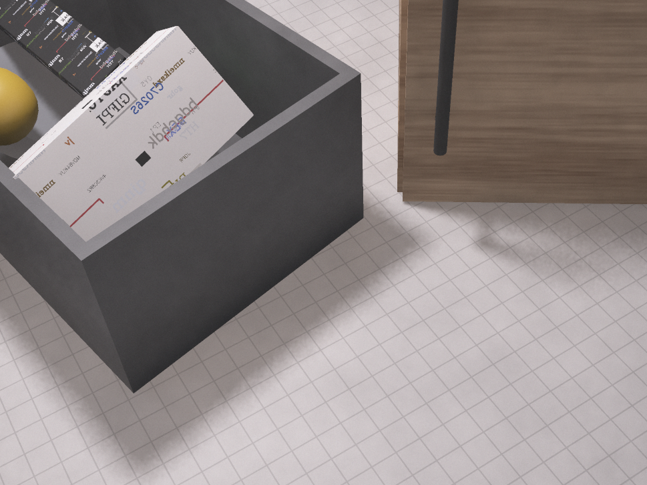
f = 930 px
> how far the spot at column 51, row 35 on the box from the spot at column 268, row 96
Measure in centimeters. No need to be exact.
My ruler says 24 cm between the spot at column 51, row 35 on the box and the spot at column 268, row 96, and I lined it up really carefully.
24 cm
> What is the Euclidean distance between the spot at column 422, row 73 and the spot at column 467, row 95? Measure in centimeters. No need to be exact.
5 cm
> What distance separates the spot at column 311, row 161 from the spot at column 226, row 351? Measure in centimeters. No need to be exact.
21 cm
